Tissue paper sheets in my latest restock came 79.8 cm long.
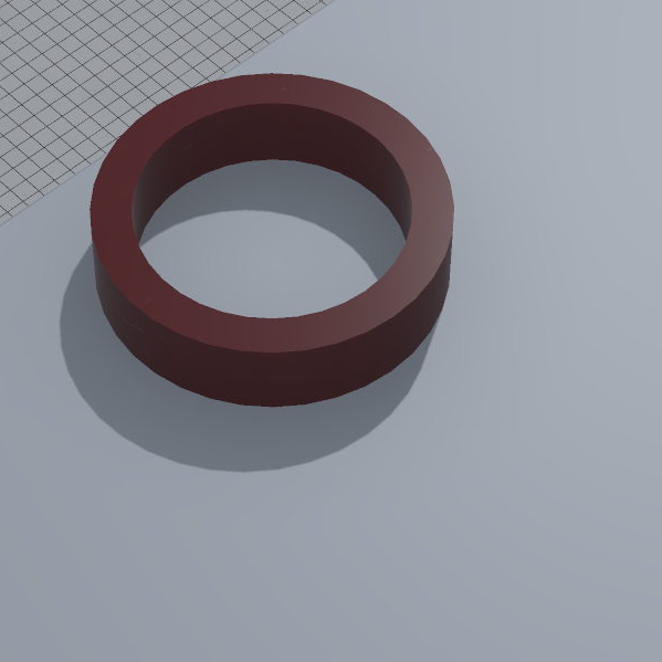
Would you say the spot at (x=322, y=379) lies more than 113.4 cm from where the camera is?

Nope

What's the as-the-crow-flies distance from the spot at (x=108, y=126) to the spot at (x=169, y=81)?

5 cm

